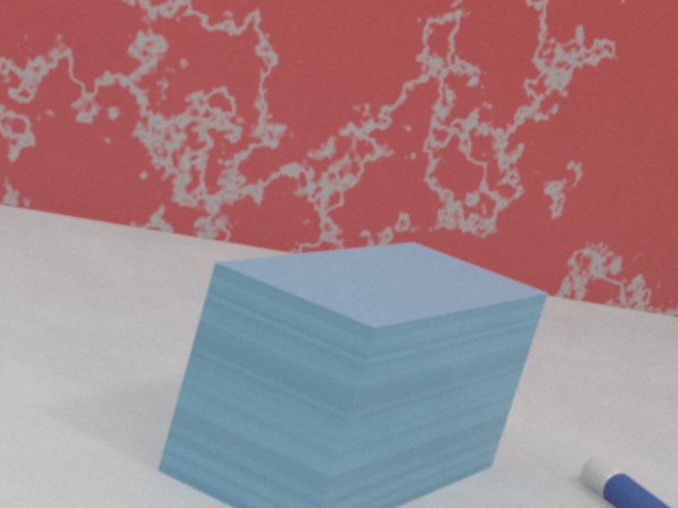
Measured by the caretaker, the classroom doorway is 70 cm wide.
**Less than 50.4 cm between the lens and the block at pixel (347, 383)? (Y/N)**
Y

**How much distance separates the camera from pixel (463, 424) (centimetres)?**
43.2 cm

